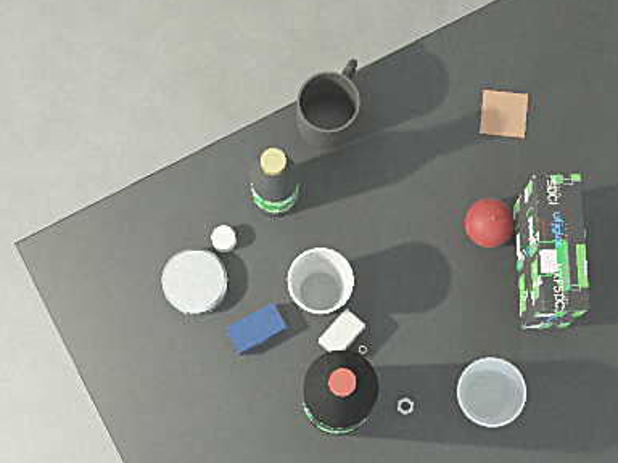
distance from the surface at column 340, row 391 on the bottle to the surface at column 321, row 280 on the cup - 0.4 m
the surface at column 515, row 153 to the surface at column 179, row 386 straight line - 0.5 m
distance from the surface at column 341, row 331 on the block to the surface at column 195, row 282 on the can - 0.2 m
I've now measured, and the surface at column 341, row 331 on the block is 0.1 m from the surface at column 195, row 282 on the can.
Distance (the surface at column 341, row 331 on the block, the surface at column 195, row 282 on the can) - 0.1 m
